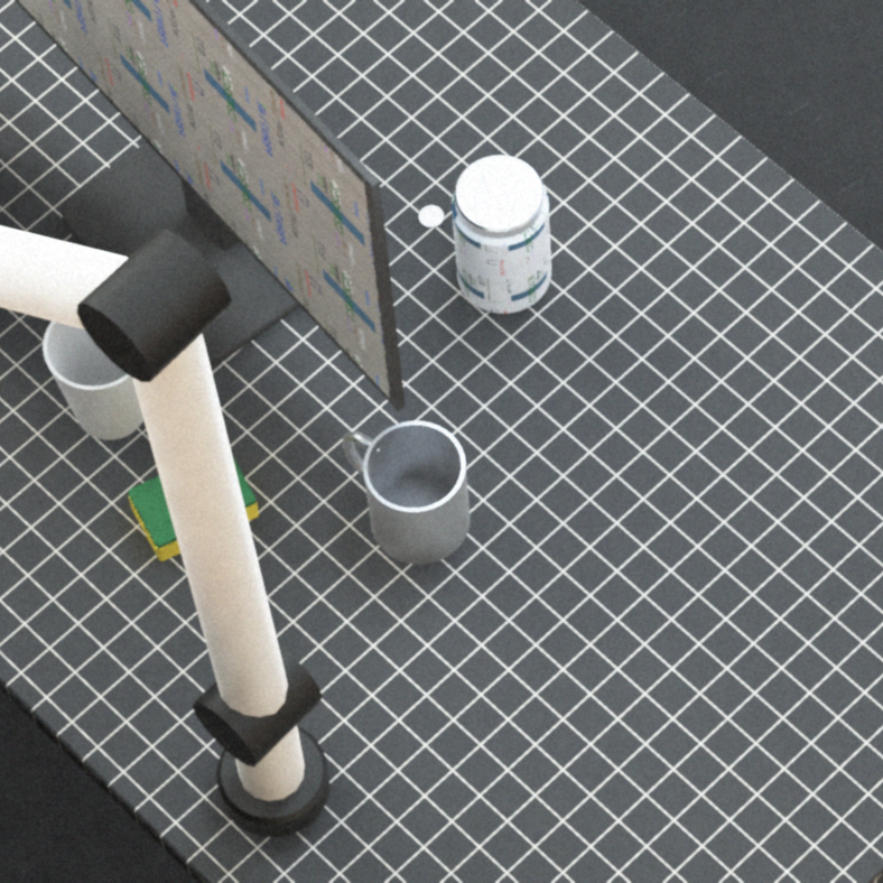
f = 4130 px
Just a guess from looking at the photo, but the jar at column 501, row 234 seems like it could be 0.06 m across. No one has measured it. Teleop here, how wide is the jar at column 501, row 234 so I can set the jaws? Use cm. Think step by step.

Distance: about 350.1 cm
Edge pixels: (454, 236), (549, 232)
Size in pixels = sqrt((549 - 454)^2 + (236 - 232)^2) = 95 px
Real size = distance * size in pixels / focal length = 350.1 * 95 / 4130 = 8.1 cm
